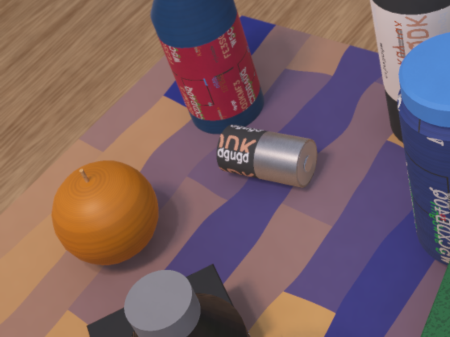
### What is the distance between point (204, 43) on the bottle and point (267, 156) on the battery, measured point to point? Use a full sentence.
In the real scene, point (204, 43) on the bottle and point (267, 156) on the battery are separated by 8.6 cm, point to point.

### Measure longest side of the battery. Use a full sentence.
Along its longest axis, the battery measures 6.8 cm.

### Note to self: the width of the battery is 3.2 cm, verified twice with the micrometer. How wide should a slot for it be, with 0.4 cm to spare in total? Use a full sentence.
Going by the figure you gave, it's 3.6 cm.

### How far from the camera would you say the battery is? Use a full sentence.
The battery sits 52.8 cm from the camera.

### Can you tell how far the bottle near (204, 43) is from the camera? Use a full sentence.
The bottle near (204, 43) has a depth from the camera of 53.5 cm.

